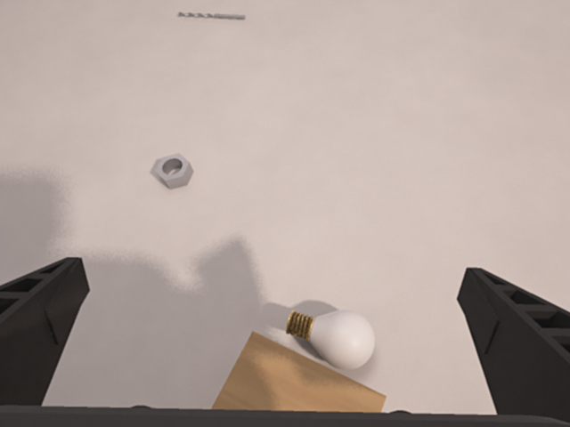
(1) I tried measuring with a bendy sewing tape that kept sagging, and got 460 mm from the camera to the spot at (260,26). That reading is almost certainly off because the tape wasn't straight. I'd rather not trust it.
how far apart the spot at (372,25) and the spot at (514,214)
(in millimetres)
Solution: 187
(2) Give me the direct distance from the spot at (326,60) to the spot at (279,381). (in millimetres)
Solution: 243
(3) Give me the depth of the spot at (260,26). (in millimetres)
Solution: 351
